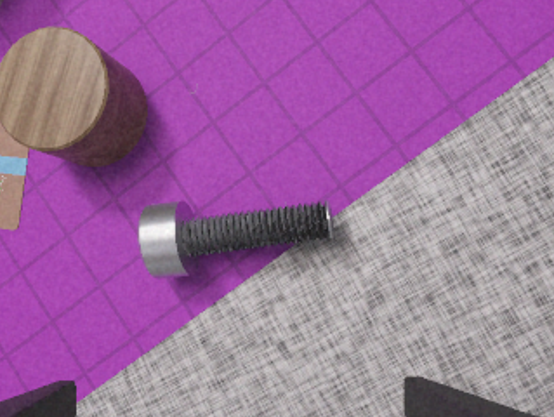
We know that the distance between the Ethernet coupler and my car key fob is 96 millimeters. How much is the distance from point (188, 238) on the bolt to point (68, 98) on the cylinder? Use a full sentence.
The segment joining point (188, 238) on the bolt and point (68, 98) on the cylinder has a length of 87 millimeters.
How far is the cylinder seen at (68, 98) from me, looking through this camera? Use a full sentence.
The camera sees the cylinder seen at (68, 98) at a depth of 281 millimeters.
